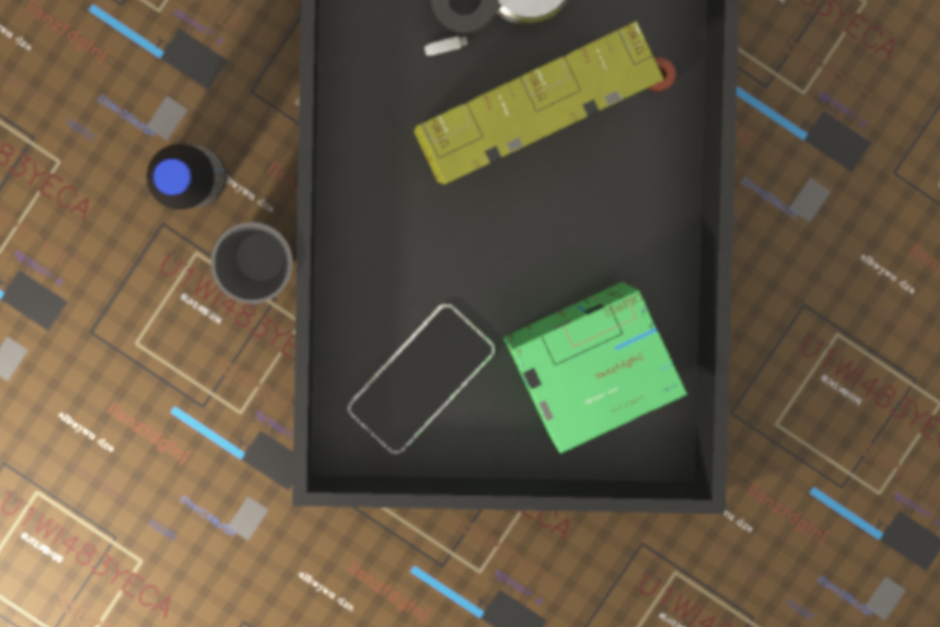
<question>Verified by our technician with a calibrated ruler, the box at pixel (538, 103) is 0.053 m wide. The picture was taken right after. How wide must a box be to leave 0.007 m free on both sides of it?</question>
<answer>That comes to 0.067 m.</answer>
